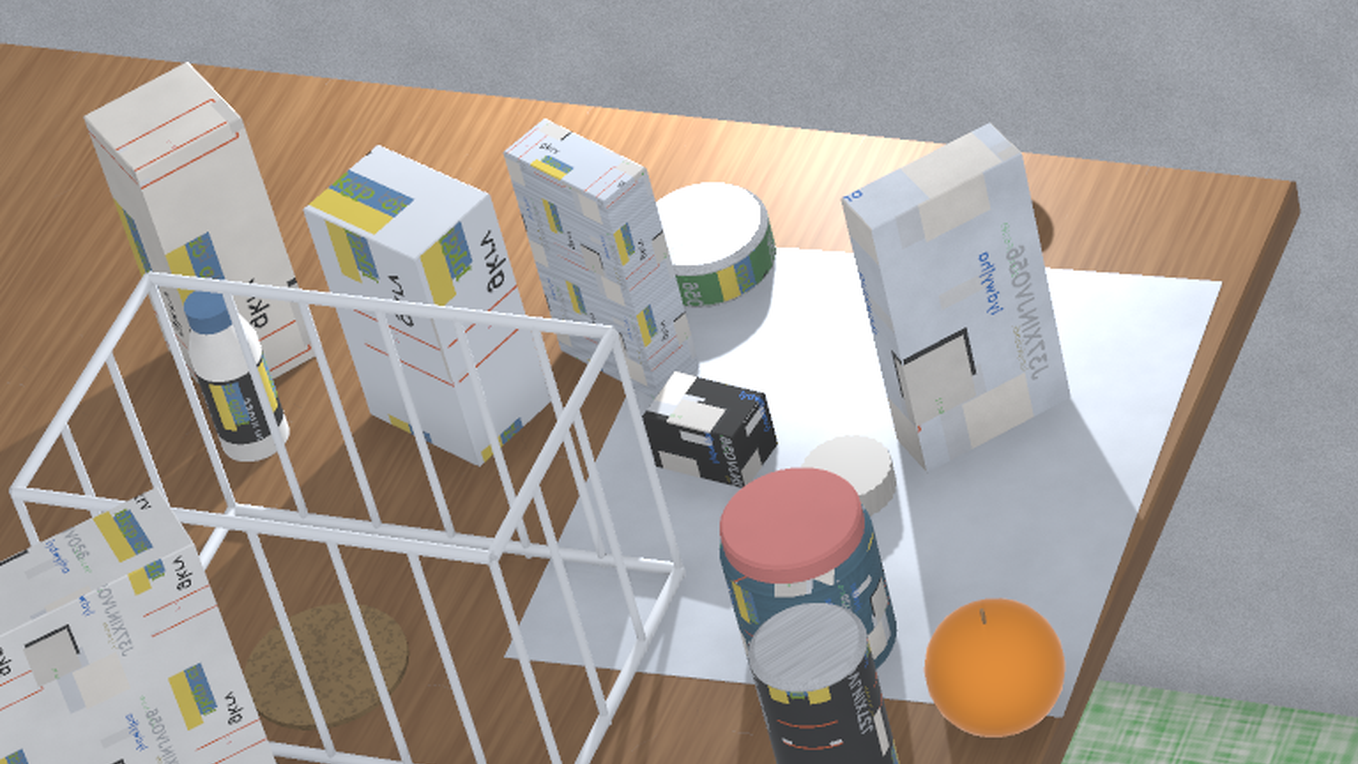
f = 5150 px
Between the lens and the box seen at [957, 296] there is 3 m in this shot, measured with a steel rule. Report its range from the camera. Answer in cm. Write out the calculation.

Distance from the camera ~ 300.0 cm (as stated)
Answer: 300.0 cm
